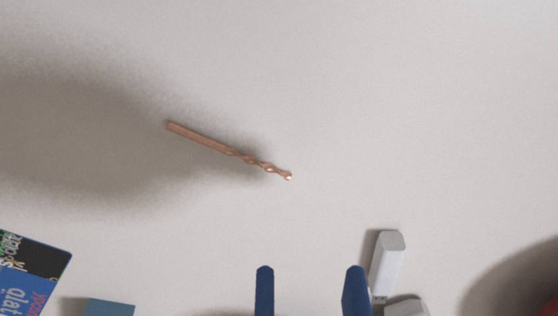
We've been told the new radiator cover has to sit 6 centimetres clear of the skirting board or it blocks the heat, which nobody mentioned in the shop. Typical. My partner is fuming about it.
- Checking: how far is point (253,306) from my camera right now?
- 24.5 centimetres
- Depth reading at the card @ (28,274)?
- 22.2 centimetres
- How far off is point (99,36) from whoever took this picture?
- 13.4 centimetres
